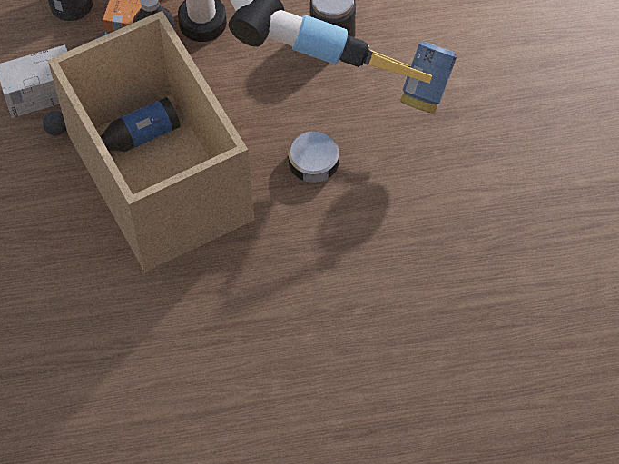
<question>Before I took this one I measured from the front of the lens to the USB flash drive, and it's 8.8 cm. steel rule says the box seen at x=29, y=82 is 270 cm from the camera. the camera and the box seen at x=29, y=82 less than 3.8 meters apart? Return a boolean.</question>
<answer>true</answer>
